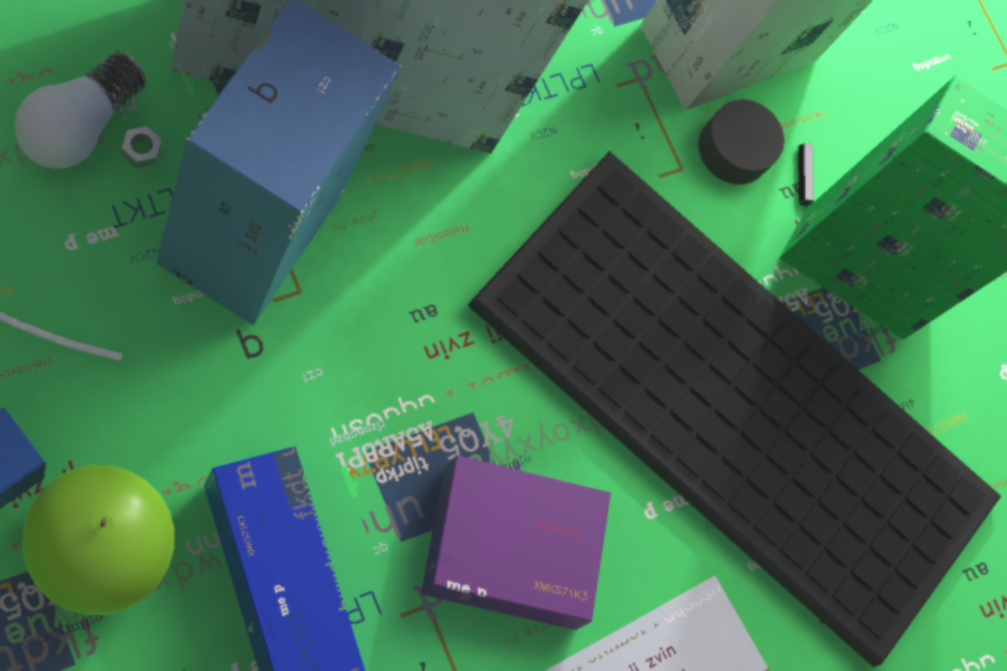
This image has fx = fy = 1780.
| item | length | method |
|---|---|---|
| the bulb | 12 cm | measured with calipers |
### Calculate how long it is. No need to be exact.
12 cm.

